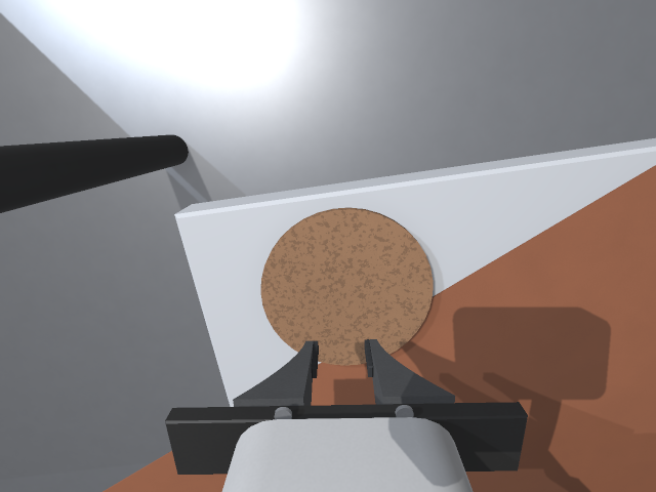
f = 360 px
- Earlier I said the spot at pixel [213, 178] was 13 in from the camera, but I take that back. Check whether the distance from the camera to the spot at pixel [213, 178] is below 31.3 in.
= no
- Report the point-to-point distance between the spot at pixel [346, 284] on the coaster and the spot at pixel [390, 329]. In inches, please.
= 1.5
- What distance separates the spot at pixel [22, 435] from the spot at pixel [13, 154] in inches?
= 60.2
